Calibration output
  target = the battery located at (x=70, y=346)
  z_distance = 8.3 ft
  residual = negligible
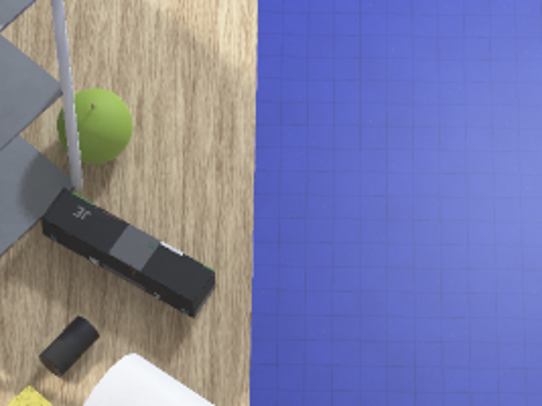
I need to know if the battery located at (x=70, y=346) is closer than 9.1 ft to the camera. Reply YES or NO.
YES.

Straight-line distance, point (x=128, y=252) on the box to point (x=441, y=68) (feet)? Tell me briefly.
2.6 ft

